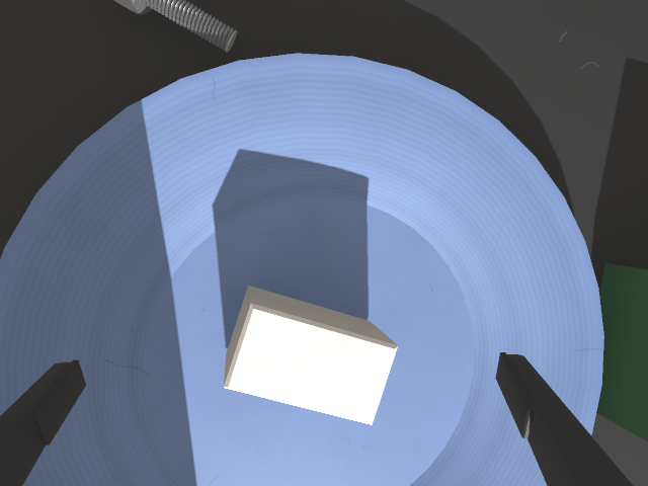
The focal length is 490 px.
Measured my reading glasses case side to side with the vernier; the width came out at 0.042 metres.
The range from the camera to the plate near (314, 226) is 0.17 metres.
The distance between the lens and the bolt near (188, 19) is 0.15 metres.
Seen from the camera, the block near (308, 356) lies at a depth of 0.14 metres.
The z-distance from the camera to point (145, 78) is 0.16 metres.
